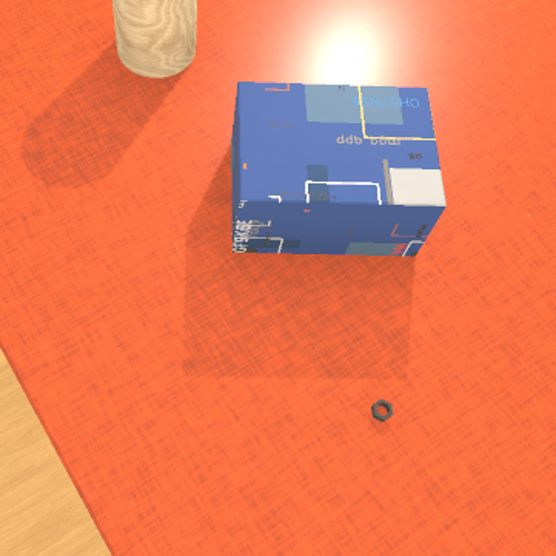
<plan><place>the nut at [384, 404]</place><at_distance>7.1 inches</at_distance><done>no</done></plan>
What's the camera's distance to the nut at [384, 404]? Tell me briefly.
15.9 inches from the camera.
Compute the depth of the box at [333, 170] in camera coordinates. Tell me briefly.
Close to 15.6 inches.
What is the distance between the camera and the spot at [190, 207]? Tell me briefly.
I'd estimate 17.5 inches.
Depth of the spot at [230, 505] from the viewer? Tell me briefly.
About 14.8 inches from the camera.
